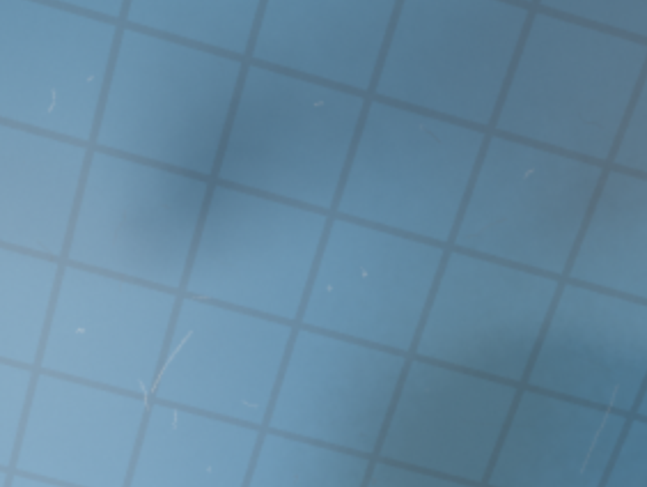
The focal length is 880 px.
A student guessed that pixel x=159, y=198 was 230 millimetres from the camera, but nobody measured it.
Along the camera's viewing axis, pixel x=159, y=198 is 217 millimetres out.
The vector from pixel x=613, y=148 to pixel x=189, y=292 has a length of 112 millimetres.
